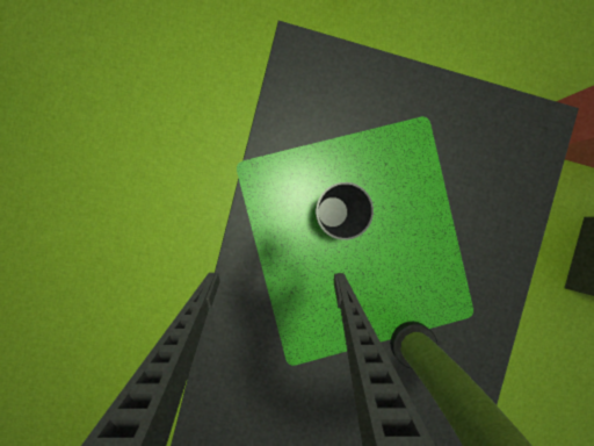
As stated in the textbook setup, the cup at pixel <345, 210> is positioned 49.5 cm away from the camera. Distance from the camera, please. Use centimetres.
49.5 cm
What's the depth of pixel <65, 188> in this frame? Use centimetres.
129.9 cm
